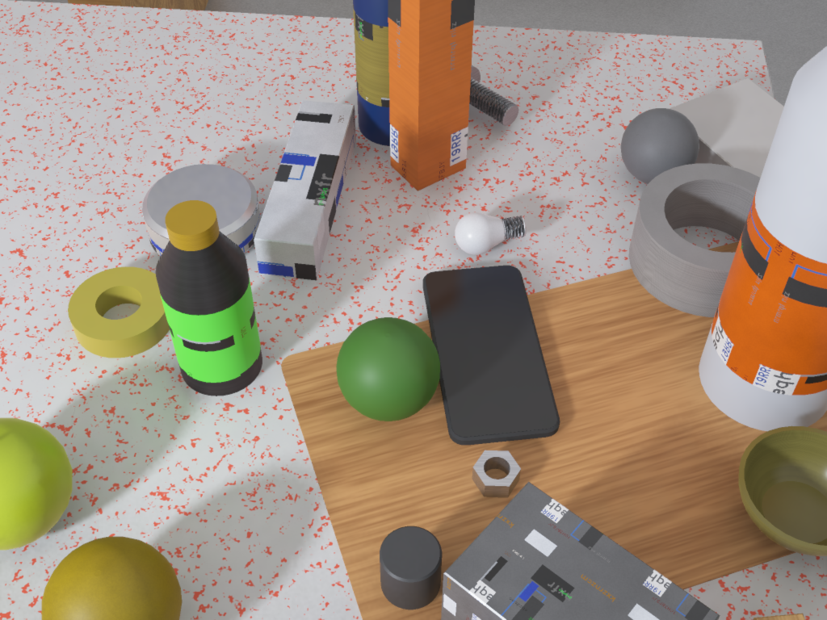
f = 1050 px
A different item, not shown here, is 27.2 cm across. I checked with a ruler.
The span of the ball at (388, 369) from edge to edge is 6.5 cm.
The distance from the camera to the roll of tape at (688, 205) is 79.5 cm.
